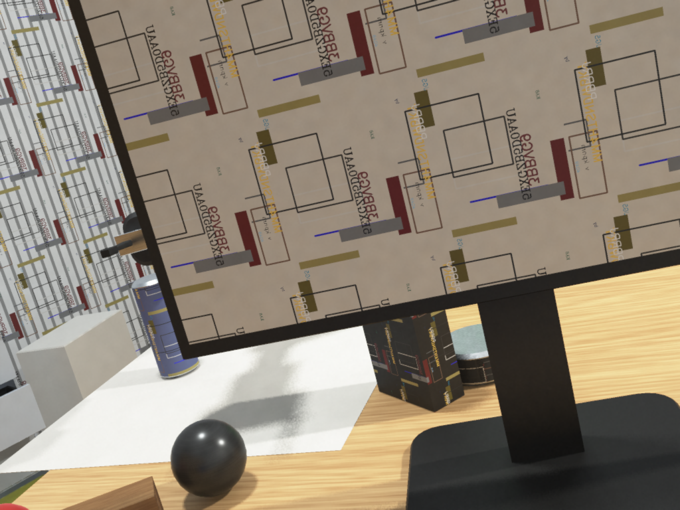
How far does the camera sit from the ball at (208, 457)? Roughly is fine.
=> About 63 cm
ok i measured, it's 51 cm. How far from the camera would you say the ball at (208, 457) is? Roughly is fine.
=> 51 cm
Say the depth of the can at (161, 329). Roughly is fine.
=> About 78 cm
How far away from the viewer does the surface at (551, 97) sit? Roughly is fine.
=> About 40 cm
